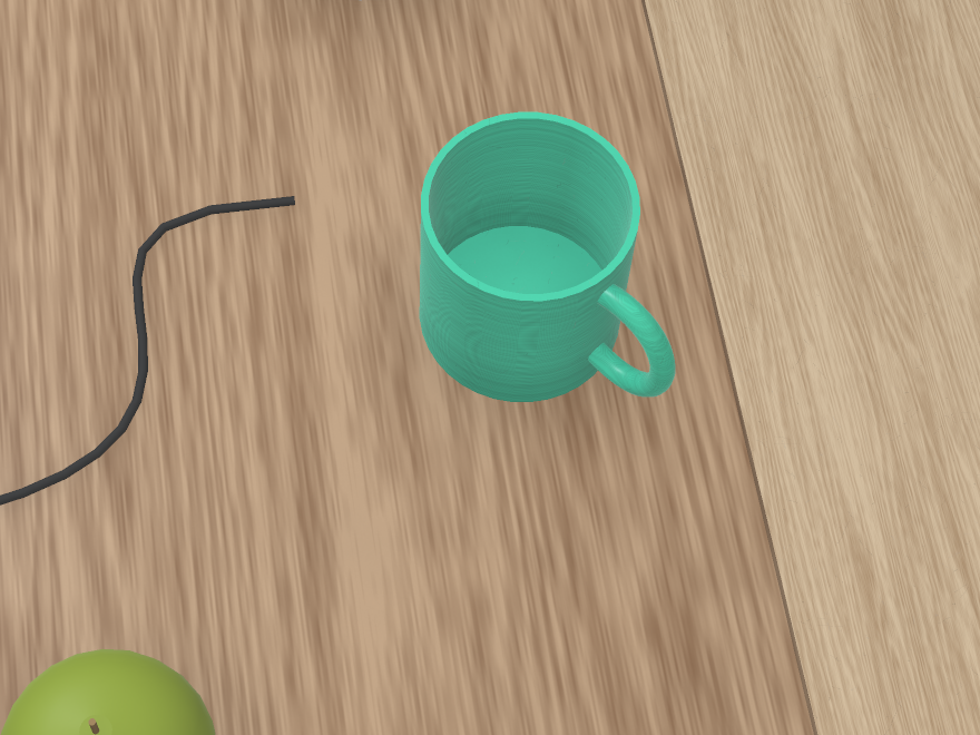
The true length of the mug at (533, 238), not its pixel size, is 117 mm.
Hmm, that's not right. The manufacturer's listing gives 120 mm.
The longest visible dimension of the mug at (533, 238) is 120 mm.
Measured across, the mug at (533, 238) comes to 84 mm.
